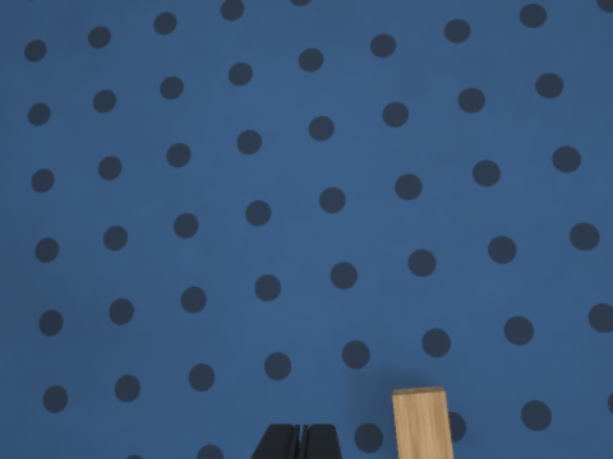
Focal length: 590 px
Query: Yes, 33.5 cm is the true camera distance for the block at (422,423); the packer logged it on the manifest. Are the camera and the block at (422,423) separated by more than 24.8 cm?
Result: Yes
